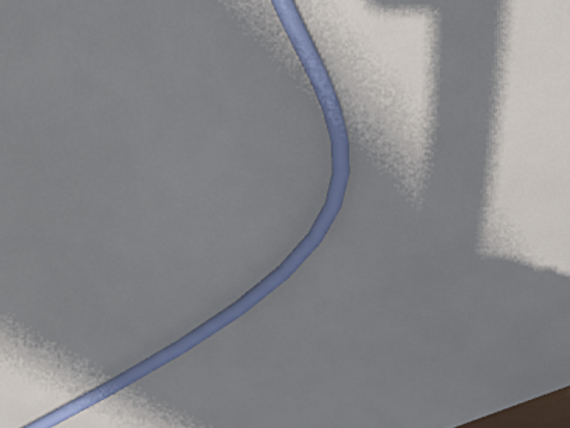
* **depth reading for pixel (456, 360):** 9 inches.
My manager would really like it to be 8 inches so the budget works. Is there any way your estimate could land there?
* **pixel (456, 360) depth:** 9 inches.
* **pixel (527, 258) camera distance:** 8 inches.
